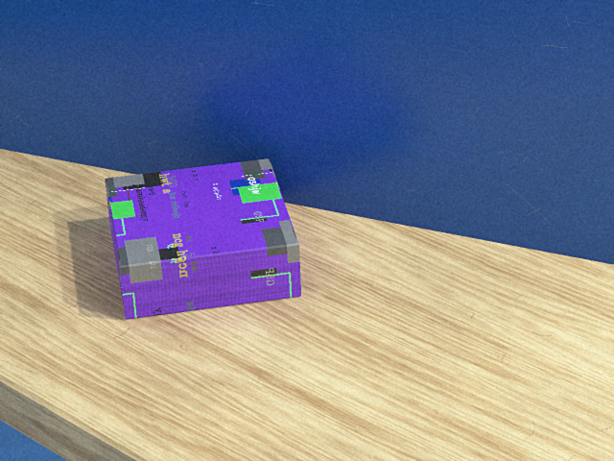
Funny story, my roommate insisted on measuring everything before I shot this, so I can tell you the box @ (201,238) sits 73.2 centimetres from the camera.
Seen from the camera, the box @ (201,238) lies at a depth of 73.2 centimetres.
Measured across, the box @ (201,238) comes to 7.9 centimetres.
